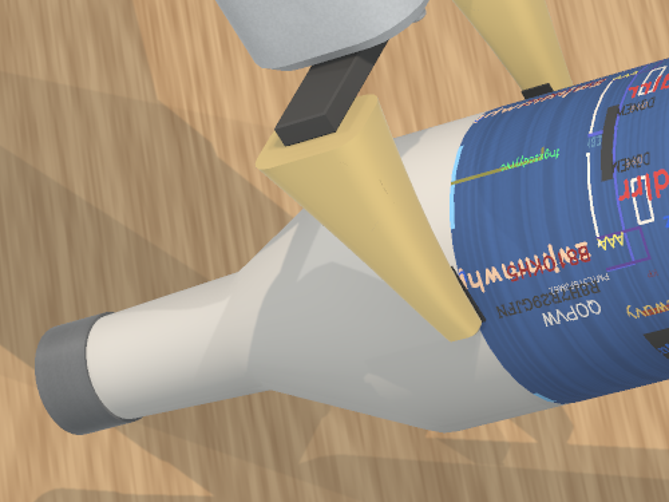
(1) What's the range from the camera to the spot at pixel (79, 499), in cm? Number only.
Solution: 135.1
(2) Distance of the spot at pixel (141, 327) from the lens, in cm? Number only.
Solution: 122.9
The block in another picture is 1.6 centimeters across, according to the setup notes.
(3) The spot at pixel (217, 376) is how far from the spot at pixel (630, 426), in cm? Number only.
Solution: 19.1
